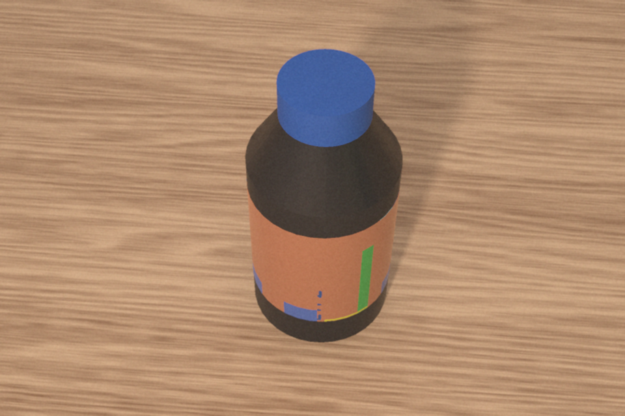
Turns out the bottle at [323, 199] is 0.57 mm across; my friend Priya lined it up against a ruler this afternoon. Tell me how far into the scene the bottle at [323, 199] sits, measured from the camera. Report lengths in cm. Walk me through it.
0.57 mm can't be right, so I'll go by the picture.
Physical size ≈ 5.0 cm
Edges: (248, 200), (399, 191)
Apparent size = √((399 - 248)² + (200 - 191)²) = 151 px
Focal length ≈ 900 px
Depth = focal length × physical size / apparent size = 900 × 5.0 / 151 = 29.8 cm
